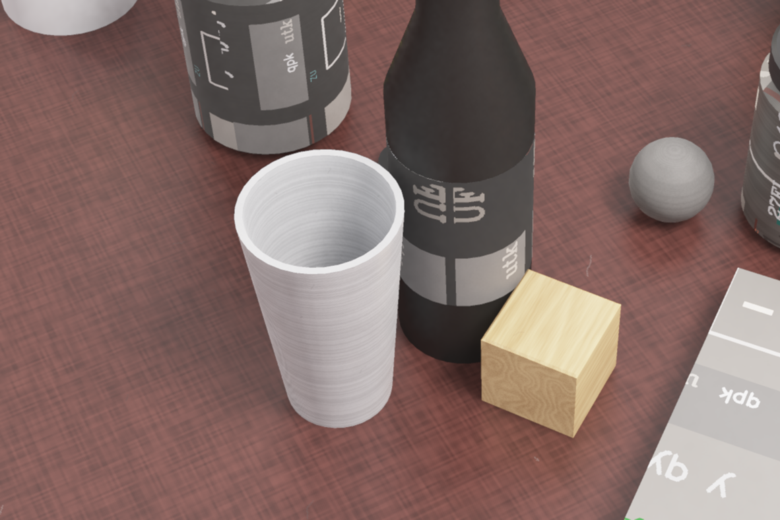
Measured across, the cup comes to 5.8 cm.
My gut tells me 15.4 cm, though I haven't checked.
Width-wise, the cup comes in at 5.8 cm.
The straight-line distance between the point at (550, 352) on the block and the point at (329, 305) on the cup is 10 cm.
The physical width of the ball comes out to 3.9 cm.
